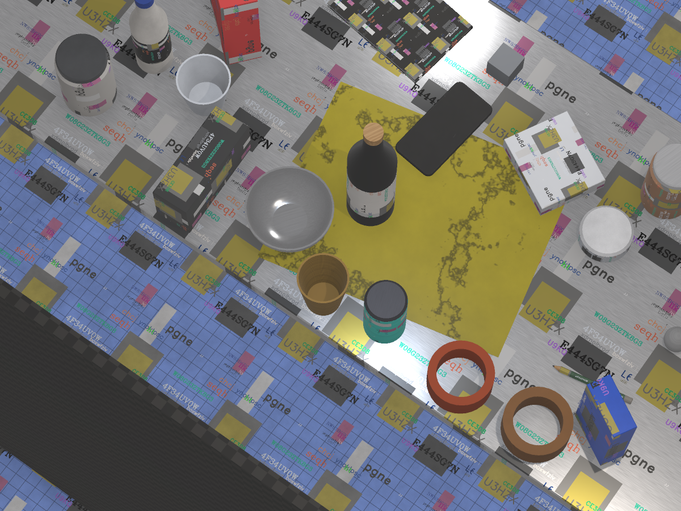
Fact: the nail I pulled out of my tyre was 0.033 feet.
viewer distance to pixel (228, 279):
14.6 feet
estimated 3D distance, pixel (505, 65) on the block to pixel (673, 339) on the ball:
1.7 feet
